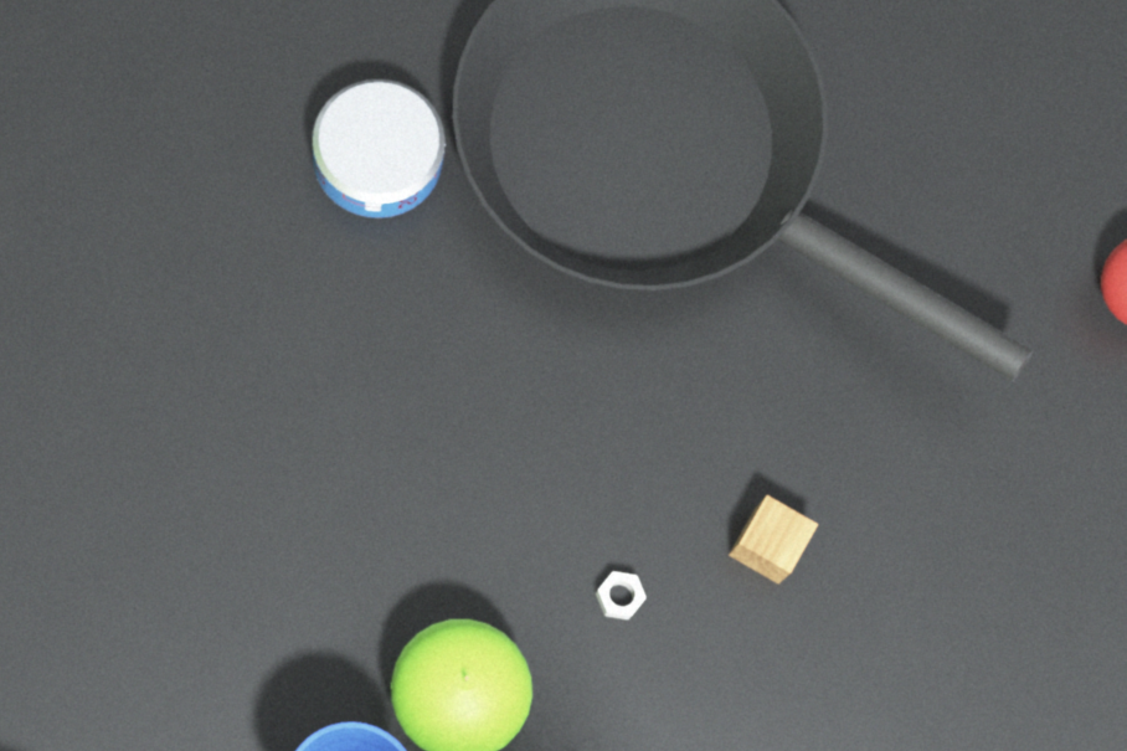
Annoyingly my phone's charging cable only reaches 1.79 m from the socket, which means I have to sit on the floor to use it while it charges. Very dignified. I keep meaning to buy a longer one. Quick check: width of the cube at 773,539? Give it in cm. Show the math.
Depth ≈ 132.2 cm
Opposite edges: (746, 524), (800, 555)
Apparent size = √((800 - 746)² + (555 - 524)²) = 62 px
Focal length ≈ 2160 px
Real size = depth · apparent size / focal length = 132.2 · 62 / 2160 = 3.8 cm
